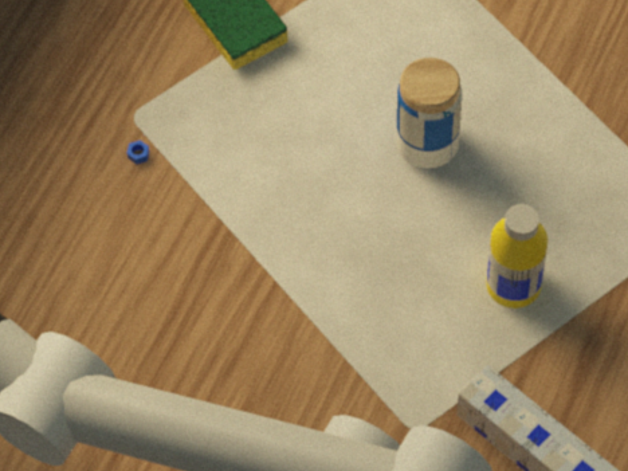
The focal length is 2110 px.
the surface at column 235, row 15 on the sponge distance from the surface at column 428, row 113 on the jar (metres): 0.26
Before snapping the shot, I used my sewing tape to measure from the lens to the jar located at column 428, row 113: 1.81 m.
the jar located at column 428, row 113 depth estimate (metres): 1.81
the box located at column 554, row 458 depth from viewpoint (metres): 1.7
